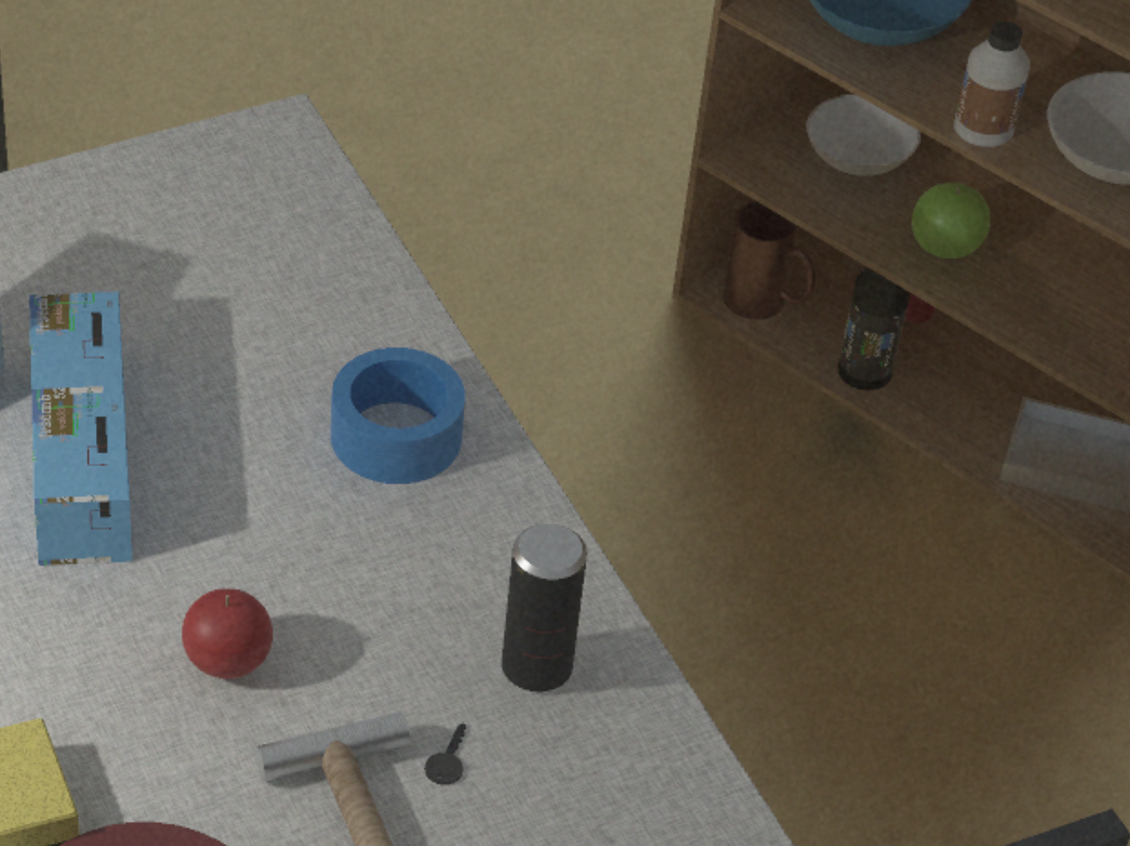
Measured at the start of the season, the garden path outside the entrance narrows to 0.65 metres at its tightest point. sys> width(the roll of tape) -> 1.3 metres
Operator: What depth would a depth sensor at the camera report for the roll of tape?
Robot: 2.47 metres
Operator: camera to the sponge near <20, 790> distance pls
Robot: 2.19 metres
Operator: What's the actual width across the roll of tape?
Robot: I think there's been a mix-up: it looks like 0.1 metres, not 1.3 metres.
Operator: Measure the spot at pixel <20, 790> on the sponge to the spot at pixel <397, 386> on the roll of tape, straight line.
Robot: 0.51 metres
